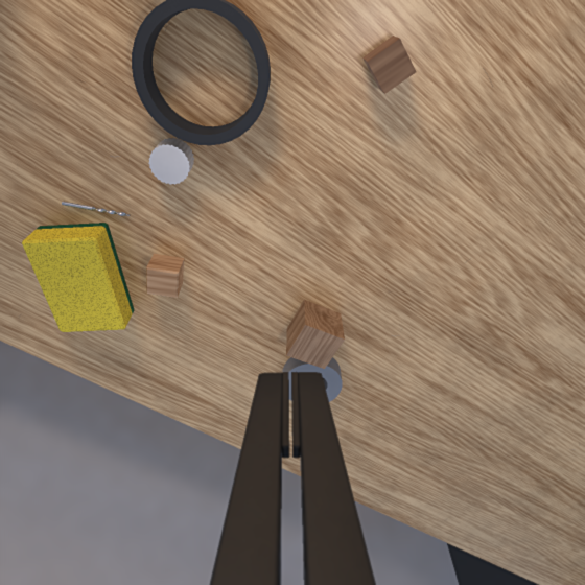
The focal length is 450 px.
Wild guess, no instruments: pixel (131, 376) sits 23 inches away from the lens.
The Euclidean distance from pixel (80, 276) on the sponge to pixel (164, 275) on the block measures 3 inches.
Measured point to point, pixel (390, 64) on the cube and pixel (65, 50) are 9 inches apart.
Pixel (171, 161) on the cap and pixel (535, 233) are 12 inches apart.
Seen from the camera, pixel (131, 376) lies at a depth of 19 inches.
